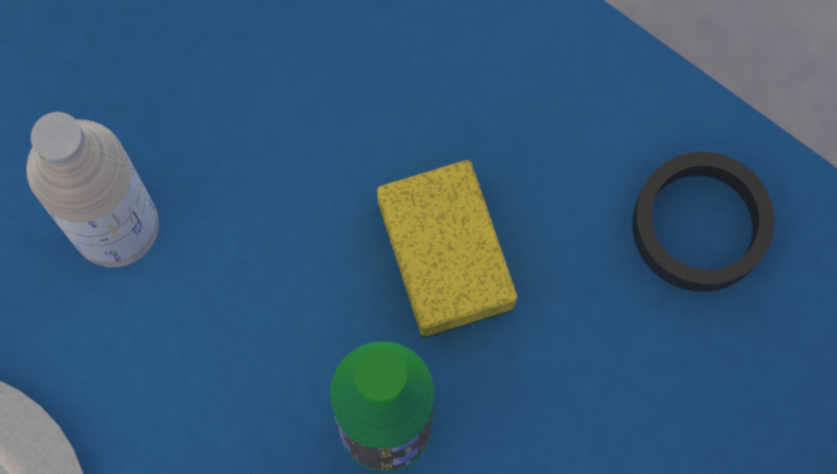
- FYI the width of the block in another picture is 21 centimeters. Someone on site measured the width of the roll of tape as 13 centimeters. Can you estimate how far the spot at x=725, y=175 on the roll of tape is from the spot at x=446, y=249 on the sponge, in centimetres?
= 27.2
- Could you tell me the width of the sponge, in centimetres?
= 9.1
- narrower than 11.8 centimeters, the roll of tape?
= no
